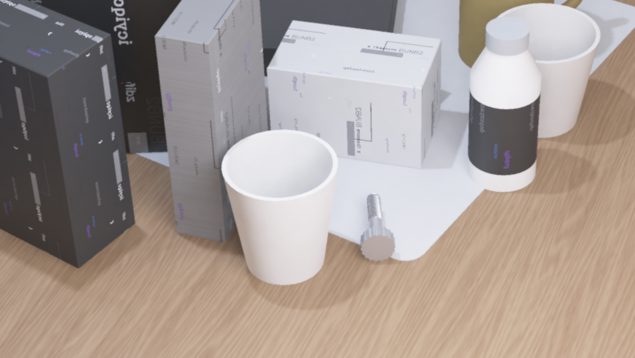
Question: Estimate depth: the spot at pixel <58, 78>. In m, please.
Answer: about 1.068 m

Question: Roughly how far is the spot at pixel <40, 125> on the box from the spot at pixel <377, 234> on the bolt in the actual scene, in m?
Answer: about 0.239 m

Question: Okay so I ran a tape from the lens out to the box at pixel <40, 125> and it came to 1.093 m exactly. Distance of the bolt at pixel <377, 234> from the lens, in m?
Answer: about 1.14 m

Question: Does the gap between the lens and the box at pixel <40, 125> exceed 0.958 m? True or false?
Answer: true

